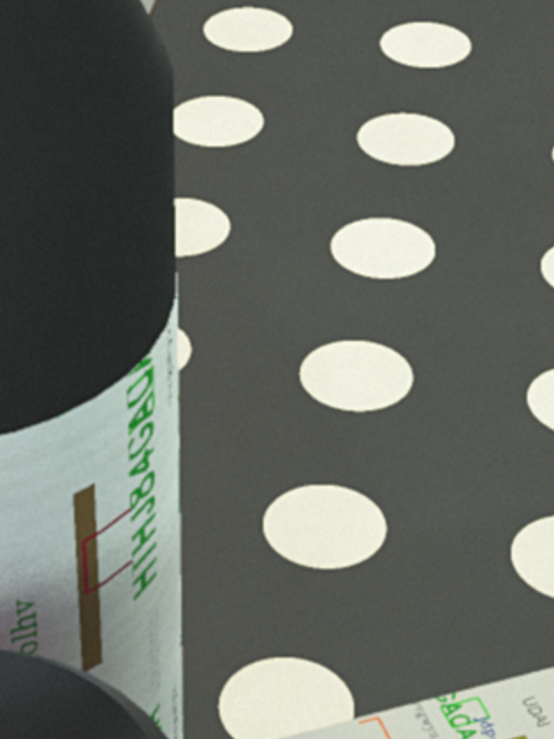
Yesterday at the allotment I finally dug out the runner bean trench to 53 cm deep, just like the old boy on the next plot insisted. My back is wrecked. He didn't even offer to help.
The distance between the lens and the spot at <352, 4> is 70.2 cm.
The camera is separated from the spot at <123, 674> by 33.8 cm.
